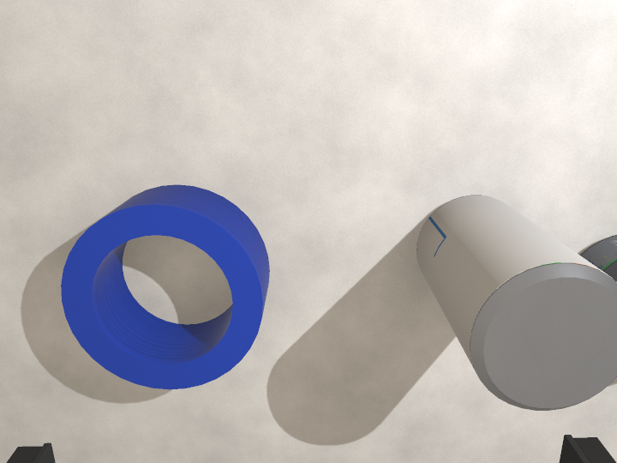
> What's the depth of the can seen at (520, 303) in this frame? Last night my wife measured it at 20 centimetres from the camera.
20 centimetres
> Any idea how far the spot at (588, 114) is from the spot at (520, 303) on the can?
Around 15.6 centimetres
